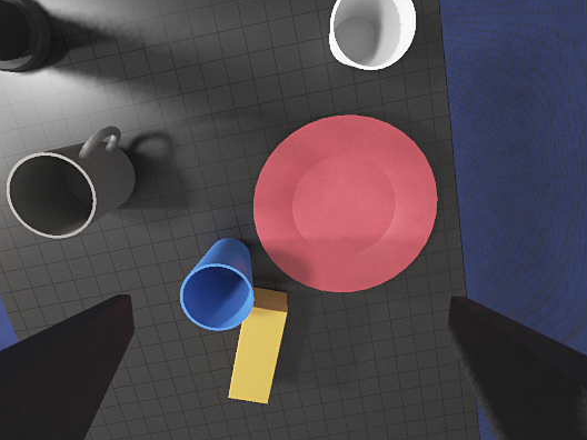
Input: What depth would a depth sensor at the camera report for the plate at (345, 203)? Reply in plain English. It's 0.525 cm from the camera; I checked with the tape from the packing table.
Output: 0.525 cm can't be right. It looks like about 0.525 meters.
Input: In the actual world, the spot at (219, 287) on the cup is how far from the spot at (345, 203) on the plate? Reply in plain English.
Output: I'd say 0.198 meters.
